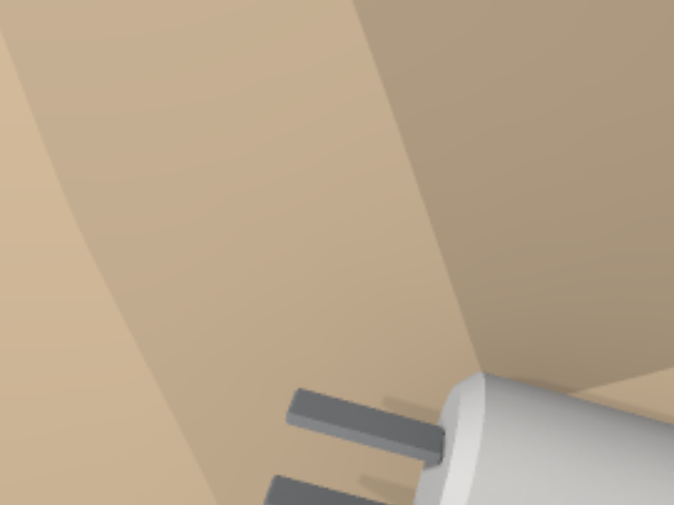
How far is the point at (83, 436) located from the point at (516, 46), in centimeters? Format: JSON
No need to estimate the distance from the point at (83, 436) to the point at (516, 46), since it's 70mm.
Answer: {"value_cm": 7}
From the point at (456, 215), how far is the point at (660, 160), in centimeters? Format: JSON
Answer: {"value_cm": 2.3}
